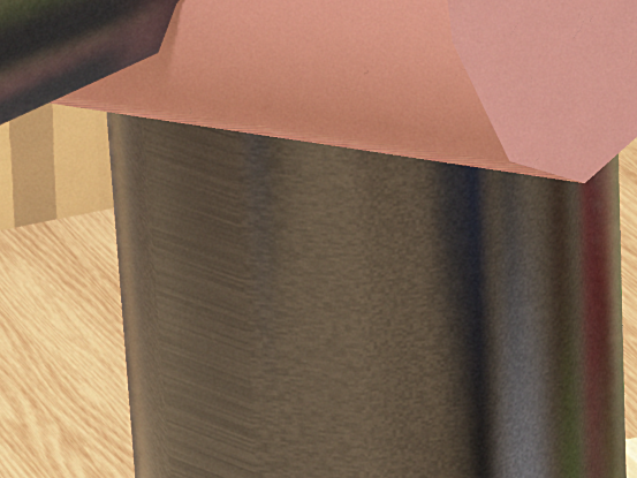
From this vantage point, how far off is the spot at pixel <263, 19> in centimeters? 39.2 cm.
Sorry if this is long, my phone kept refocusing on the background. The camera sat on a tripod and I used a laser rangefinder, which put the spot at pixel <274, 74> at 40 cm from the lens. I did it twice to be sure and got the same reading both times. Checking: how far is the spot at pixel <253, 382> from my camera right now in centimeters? 56.8 cm.
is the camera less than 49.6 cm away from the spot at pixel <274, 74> Yes.
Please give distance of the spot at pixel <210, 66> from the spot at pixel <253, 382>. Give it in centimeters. 16.8 cm.
